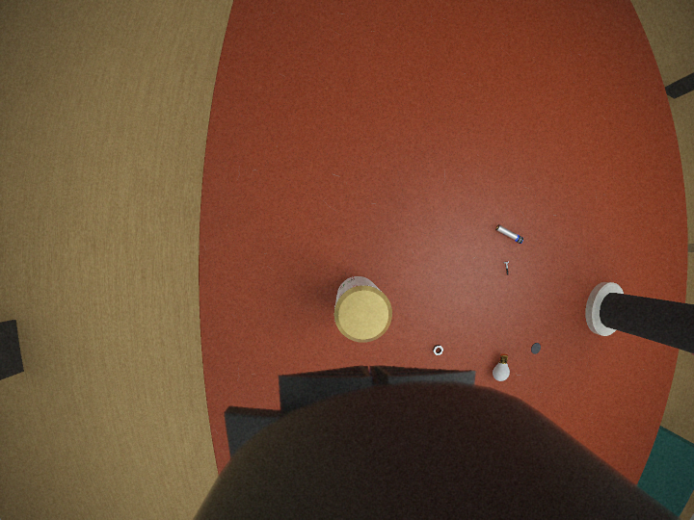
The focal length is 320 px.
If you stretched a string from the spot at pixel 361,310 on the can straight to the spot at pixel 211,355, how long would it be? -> about 26.2 centimeters
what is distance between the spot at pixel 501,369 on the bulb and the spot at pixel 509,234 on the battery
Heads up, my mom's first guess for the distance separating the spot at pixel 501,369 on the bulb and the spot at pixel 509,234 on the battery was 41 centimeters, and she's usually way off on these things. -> about 19 centimeters
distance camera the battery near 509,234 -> about 41 centimeters
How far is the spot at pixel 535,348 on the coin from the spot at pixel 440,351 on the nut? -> about 15.9 centimeters
